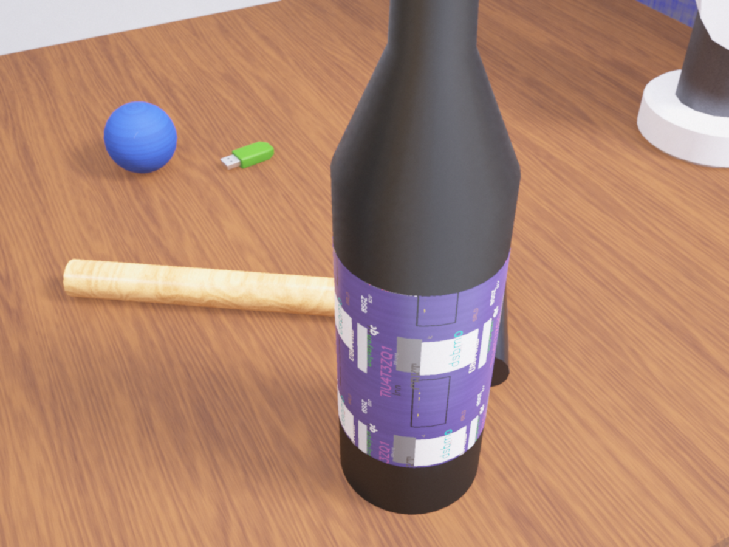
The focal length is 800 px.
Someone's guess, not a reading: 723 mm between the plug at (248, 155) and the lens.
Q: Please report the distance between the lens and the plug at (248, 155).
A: I'd say 658 mm.
